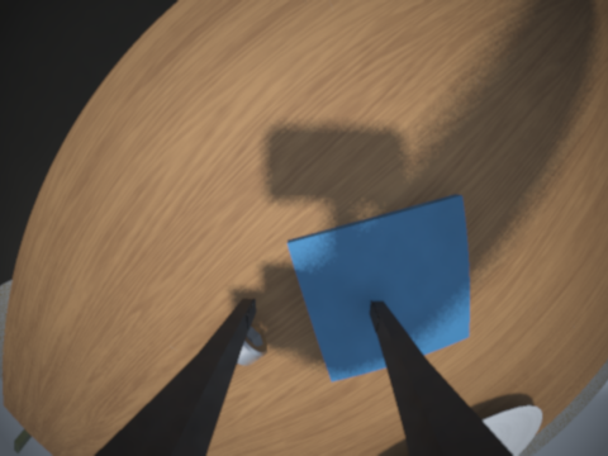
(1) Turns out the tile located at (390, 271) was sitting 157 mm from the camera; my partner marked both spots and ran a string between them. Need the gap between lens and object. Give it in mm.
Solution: 157 mm.
